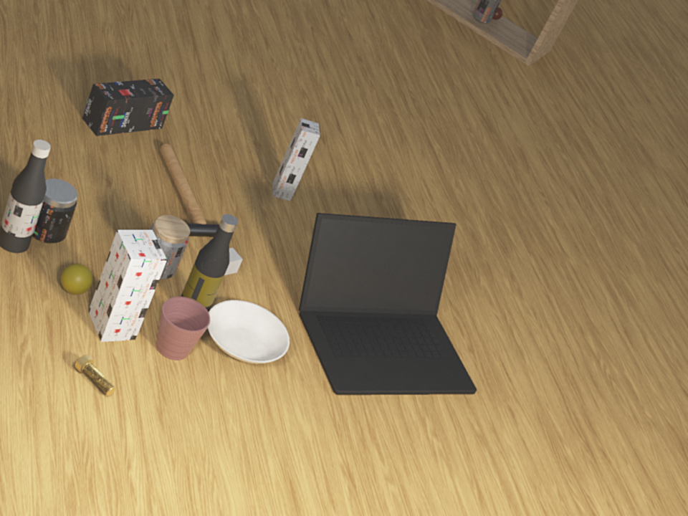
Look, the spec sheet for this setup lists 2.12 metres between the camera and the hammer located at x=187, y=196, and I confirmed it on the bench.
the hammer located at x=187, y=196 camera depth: 2.12 metres
